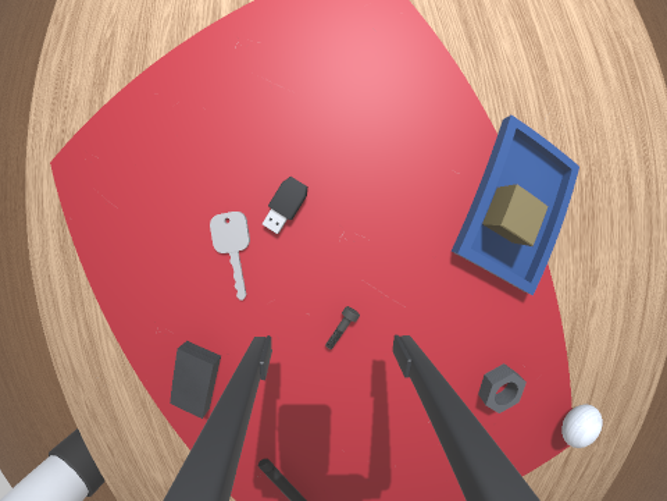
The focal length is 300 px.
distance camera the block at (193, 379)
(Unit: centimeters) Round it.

I'd say 20 centimeters.

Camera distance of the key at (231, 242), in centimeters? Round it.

Estimated at 20 centimeters.

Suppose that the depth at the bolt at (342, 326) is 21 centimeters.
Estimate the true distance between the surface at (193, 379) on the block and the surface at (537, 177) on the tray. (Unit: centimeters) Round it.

32 centimeters

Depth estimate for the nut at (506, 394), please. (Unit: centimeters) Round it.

That's 21 centimeters.

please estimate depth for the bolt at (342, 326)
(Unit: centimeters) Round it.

21 centimeters from the camera.

